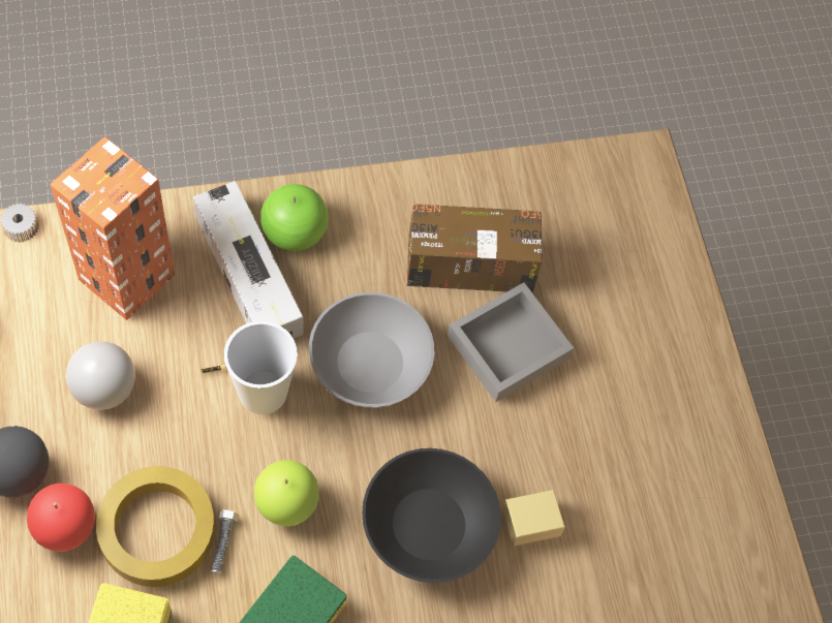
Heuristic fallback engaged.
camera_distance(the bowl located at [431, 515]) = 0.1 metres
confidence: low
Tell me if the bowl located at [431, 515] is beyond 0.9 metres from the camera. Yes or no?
yes
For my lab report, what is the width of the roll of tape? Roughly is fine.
roughly 0.1 metres
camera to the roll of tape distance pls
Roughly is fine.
roughly 1.4 metres
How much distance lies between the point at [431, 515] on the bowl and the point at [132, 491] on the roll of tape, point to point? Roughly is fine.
roughly 0.3 metres
